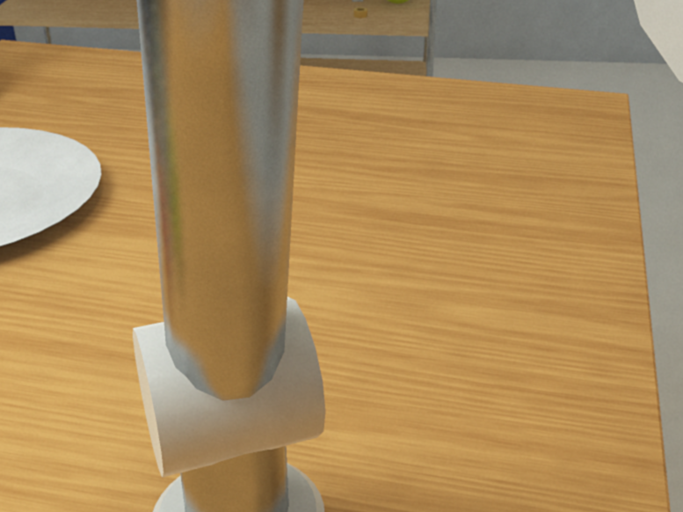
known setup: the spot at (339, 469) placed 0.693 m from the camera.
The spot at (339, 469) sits 0.693 m from the camera.
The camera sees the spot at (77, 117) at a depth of 1.253 m.
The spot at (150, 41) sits 0.355 m from the camera.
